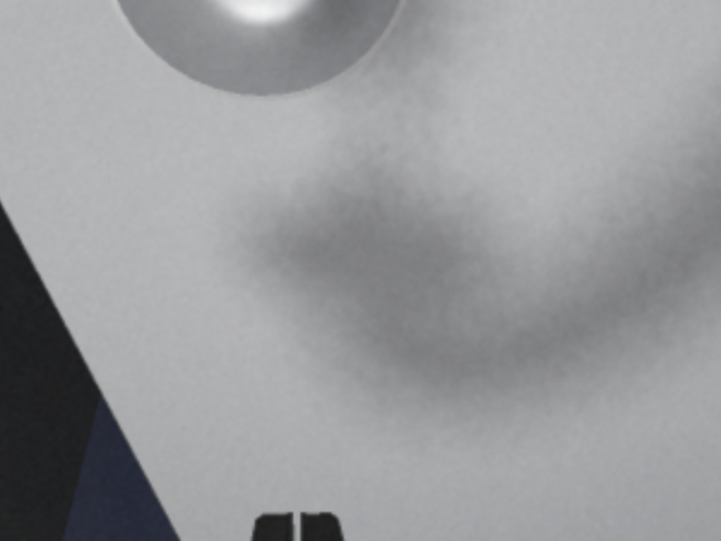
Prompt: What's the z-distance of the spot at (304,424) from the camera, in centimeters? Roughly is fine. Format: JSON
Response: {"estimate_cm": 62}

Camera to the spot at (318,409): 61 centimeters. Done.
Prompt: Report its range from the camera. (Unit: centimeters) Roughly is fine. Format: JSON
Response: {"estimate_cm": 61}

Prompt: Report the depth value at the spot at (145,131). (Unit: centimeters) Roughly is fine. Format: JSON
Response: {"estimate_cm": 44}

